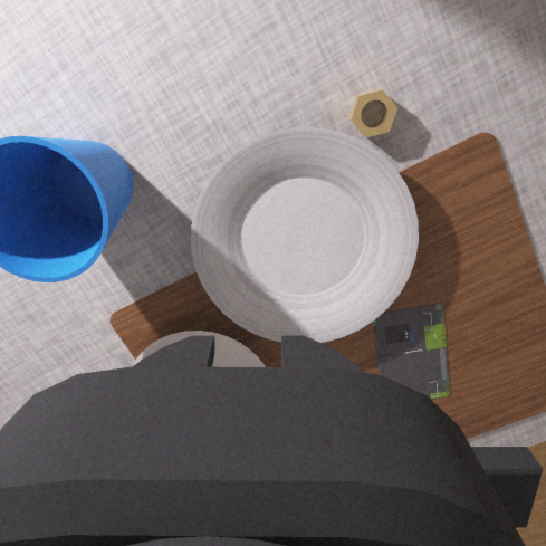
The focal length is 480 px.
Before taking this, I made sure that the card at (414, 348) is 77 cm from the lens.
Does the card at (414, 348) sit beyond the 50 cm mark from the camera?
yes
